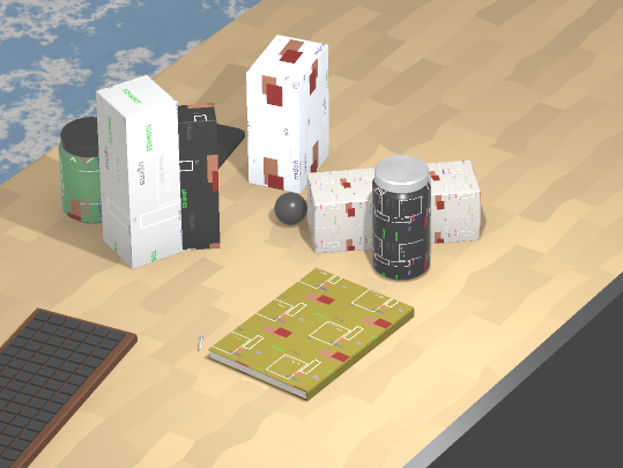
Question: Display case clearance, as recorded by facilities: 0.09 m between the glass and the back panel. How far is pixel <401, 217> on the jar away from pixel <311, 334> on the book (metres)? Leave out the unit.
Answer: 0.18

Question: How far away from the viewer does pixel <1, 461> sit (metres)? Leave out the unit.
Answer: 3.99

